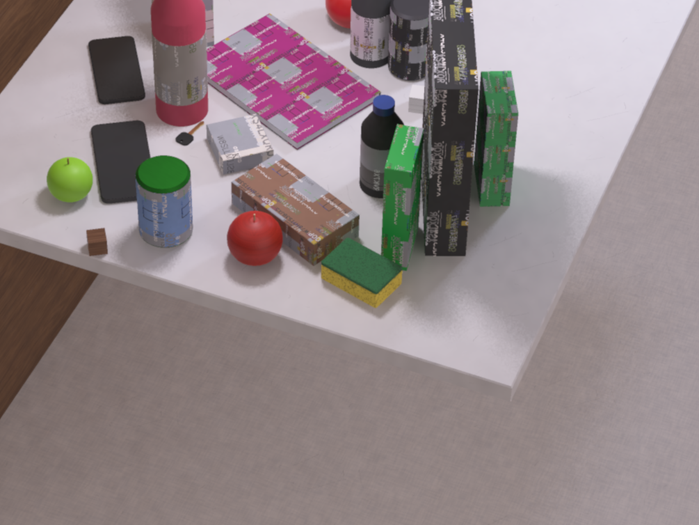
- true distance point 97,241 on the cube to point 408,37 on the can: 0.56 m.
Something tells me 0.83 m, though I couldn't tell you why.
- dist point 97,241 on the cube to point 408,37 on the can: 0.56 m.
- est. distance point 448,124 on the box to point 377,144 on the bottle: 0.2 m.
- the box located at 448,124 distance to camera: 2.95 m.
